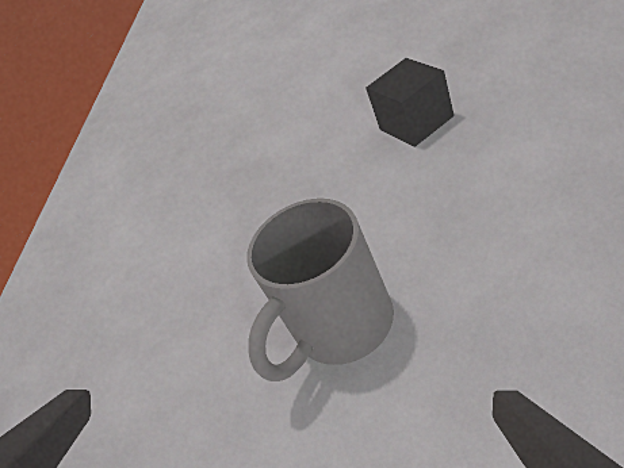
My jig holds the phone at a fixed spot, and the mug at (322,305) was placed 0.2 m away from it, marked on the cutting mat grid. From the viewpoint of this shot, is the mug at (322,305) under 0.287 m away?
yep
